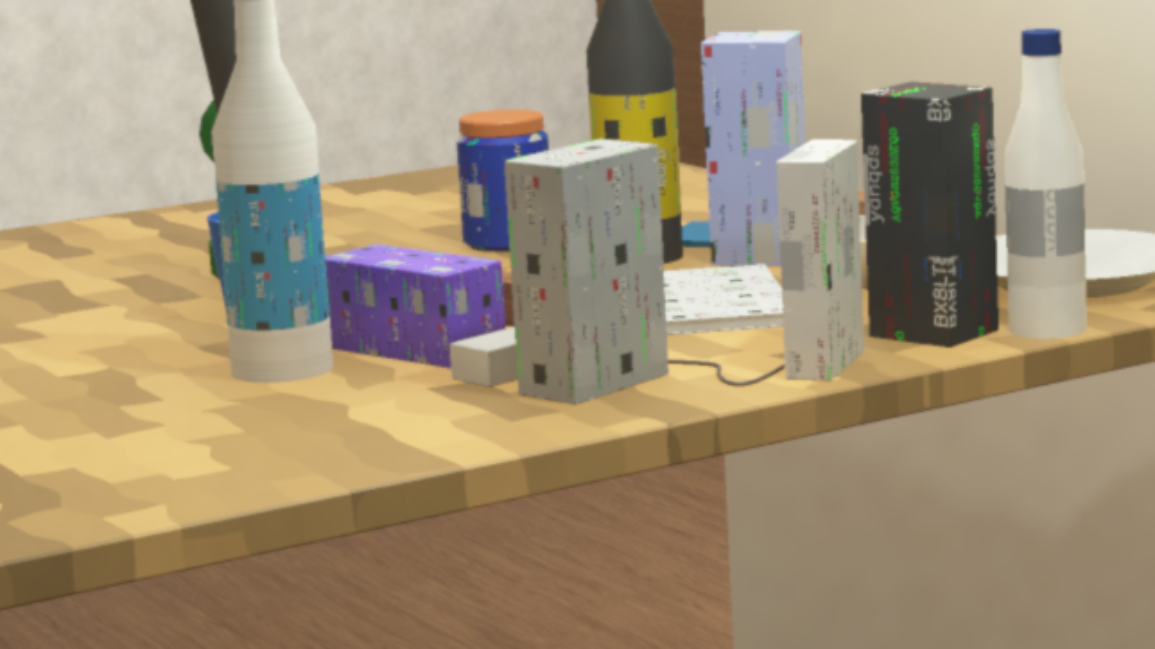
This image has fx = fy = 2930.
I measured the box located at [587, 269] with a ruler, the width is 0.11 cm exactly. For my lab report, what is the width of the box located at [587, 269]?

It looks closer to 0.11 meters, so I'd double-check that 0.11 cm.

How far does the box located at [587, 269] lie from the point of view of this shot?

around 2.08 meters

